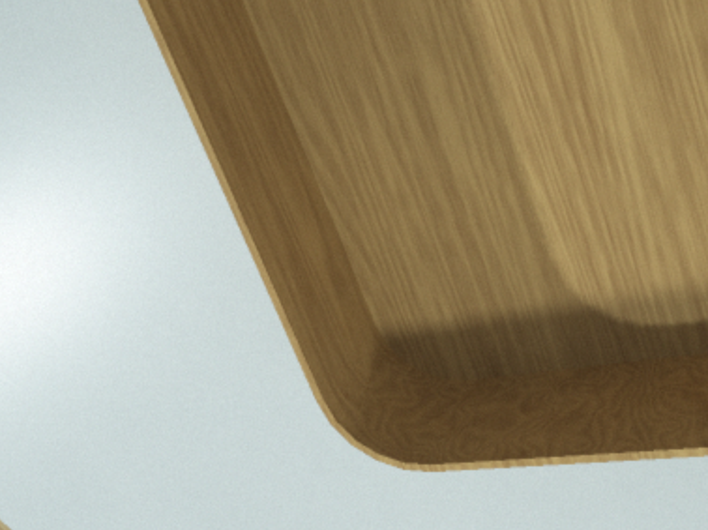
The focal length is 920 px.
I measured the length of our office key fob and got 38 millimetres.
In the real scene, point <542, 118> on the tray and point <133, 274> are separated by 160 millimetres, point to point.
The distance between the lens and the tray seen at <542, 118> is 246 millimetres.
